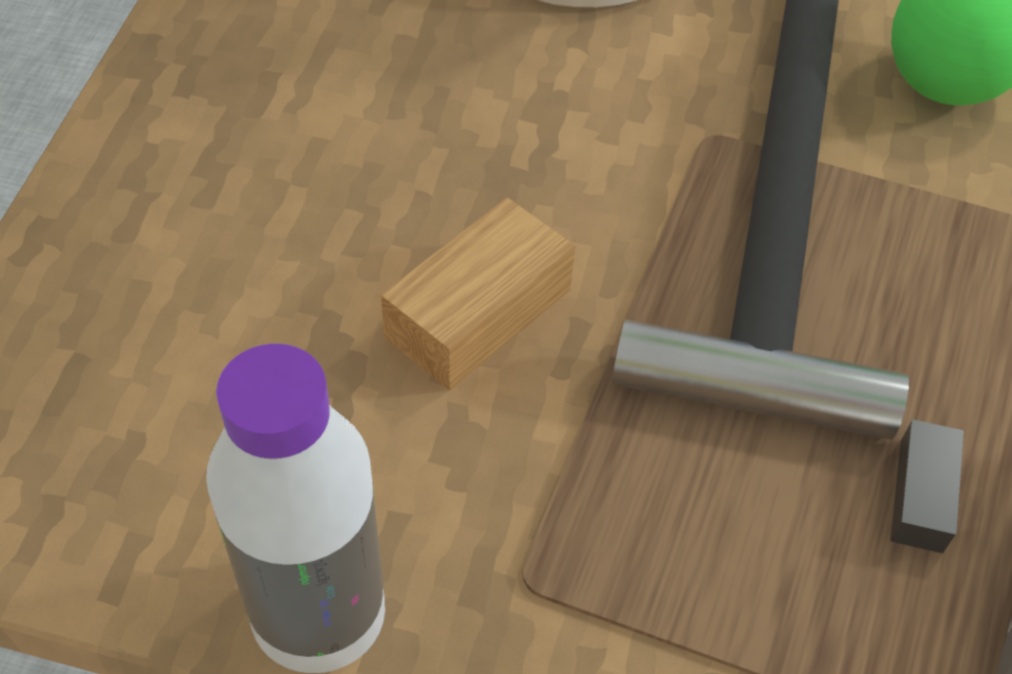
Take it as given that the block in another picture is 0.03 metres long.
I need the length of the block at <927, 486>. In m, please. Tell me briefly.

around 0.049 metres

